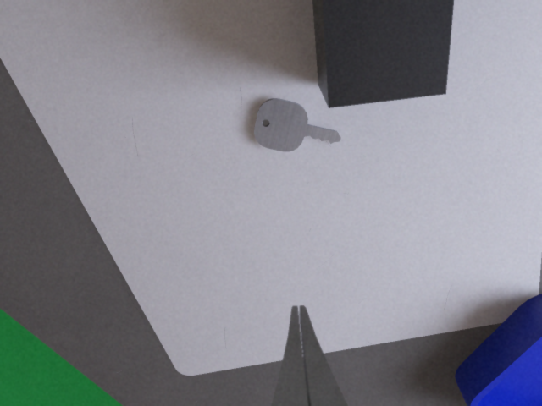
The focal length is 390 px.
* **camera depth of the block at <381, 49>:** 148 mm.
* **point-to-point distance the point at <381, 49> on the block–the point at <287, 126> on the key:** 71 mm.
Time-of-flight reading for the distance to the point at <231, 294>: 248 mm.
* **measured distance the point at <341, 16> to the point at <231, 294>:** 176 mm.
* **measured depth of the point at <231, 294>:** 248 mm.
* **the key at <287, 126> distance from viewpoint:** 192 mm.
